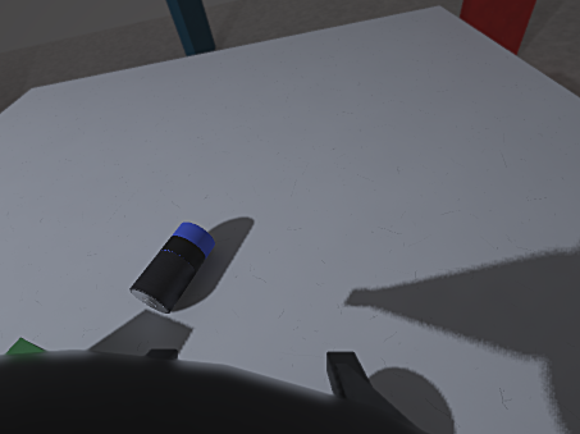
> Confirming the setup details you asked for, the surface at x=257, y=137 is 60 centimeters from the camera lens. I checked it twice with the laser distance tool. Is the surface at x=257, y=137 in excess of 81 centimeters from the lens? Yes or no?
no
